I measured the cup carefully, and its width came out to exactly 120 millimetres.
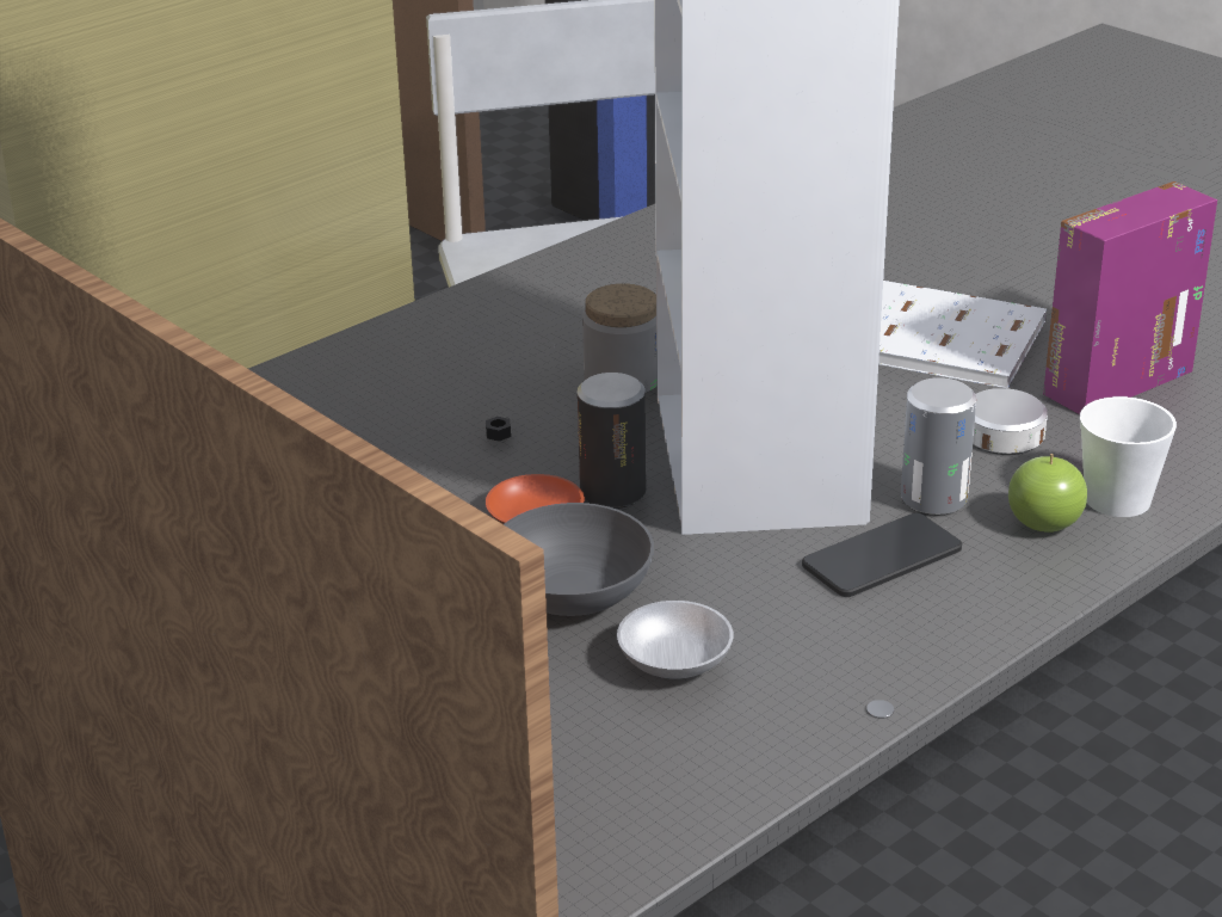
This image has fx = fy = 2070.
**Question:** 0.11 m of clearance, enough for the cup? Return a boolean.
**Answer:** False

